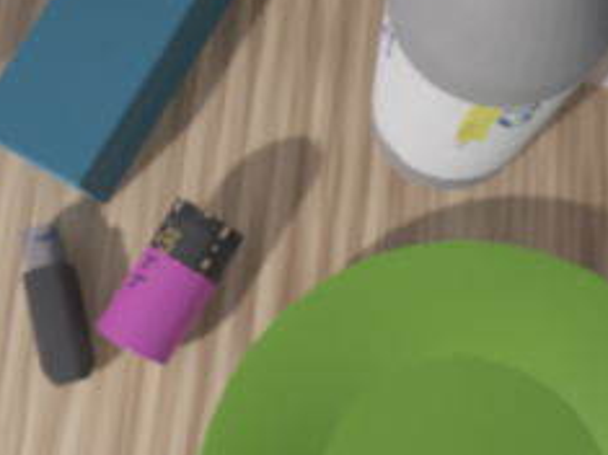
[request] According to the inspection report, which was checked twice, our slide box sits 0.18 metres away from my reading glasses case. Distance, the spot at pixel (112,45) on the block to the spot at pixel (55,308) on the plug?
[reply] 0.09 metres.
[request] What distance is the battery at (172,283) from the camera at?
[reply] 0.203 metres.
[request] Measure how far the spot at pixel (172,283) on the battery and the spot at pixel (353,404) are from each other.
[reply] 0.072 metres.
